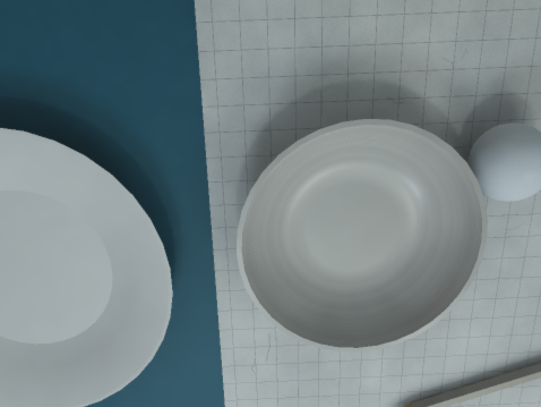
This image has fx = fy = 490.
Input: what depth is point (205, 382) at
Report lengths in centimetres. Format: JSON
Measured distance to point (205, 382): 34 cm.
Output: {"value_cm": 34}
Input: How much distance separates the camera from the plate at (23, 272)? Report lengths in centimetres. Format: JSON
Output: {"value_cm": 30.3}
